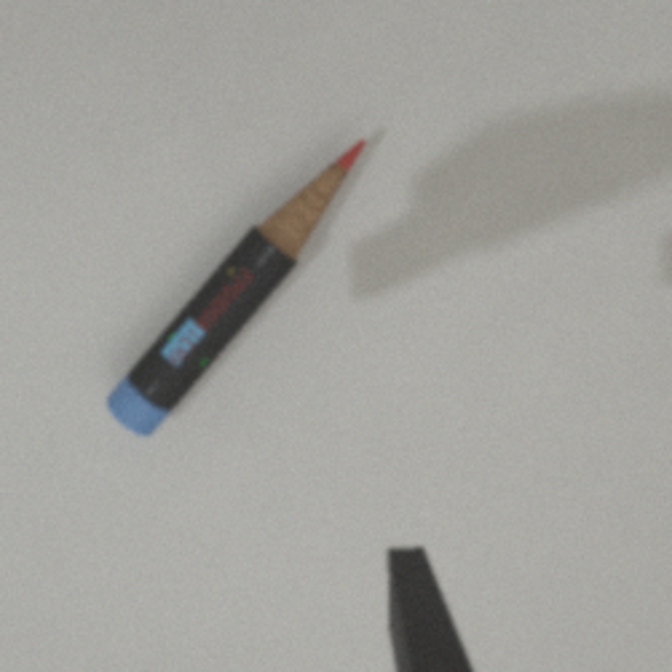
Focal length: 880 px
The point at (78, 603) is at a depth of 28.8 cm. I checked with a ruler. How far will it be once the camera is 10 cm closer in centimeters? 18.8 cm
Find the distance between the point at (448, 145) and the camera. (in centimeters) 26.6 cm
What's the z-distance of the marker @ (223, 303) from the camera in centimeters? 25.4 cm
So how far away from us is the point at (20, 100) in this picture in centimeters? 25.5 cm
